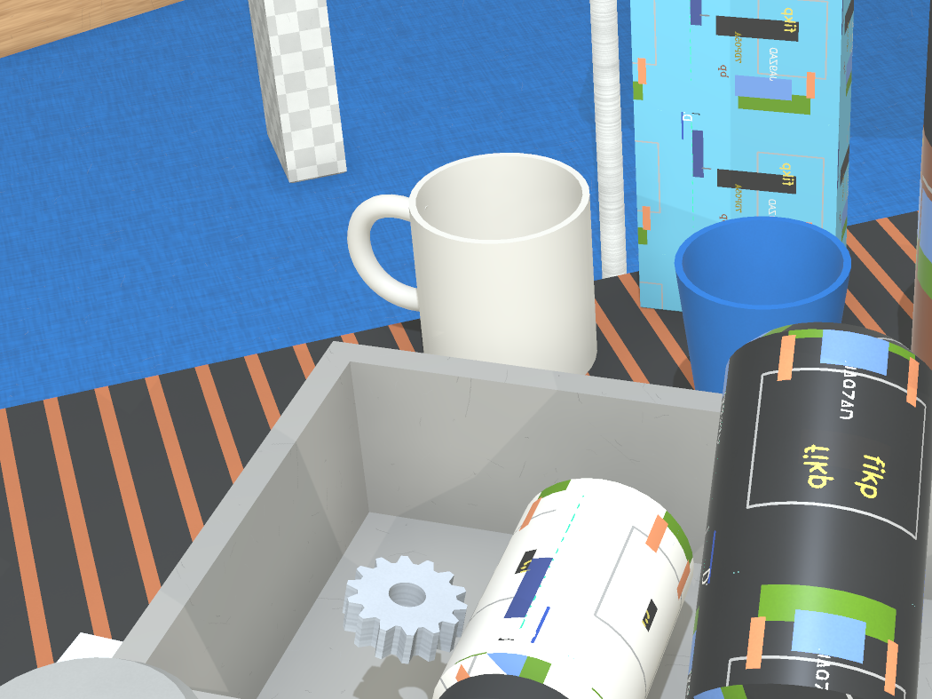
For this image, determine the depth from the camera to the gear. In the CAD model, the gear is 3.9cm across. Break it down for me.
Physical size ≈ 3.9 cm, as given
Edge pixels: (345, 597), (463, 621)
Size in pixels = √((463 − 345)² + (621 − 597)²) = 120 px
Focal length ≈ 2100 px
Distance from the camera = focal length × physical size ÷ size in pixels = 2100 × 3.9 ÷ 120 = 68.2 cm
